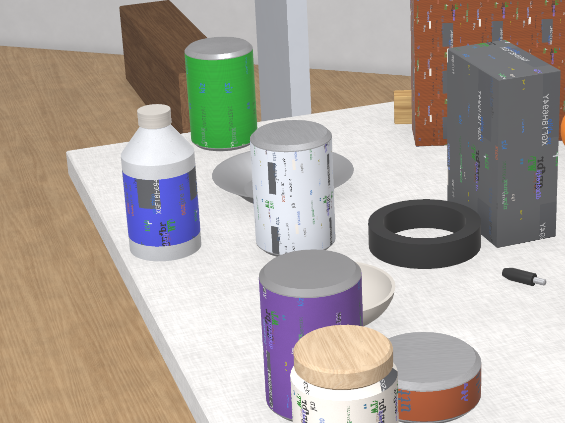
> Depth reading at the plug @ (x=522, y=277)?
About 48.9 inches
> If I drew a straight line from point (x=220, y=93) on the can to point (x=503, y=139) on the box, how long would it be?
About 15.1 inches
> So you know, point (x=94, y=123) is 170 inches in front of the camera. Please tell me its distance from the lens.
170 inches
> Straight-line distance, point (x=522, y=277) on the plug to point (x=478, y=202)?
About 4.4 inches
